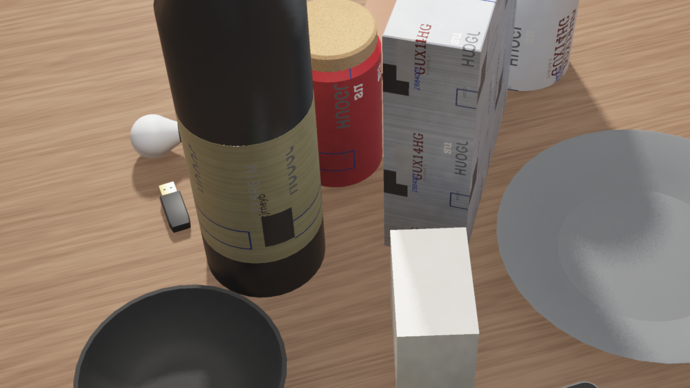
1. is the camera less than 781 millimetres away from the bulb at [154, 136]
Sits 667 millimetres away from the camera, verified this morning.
yes
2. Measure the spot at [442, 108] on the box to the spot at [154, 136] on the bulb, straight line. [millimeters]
213
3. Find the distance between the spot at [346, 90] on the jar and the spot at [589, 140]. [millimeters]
165
